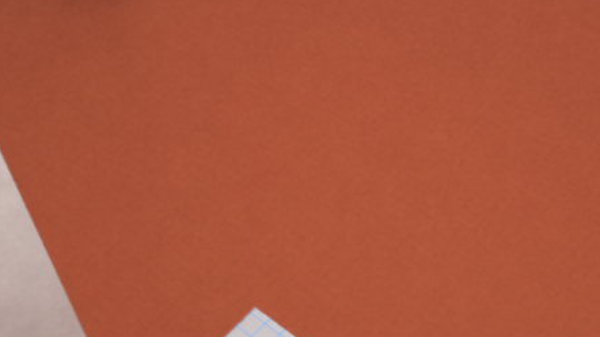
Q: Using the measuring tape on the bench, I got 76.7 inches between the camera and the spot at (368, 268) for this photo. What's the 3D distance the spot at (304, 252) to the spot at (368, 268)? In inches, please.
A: Approx. 6.9 inches
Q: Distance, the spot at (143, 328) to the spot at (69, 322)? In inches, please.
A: Approx. 26.4 inches
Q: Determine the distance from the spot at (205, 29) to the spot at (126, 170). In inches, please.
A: Approx. 26.7 inches
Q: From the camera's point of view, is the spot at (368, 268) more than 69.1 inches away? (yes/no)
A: Yes
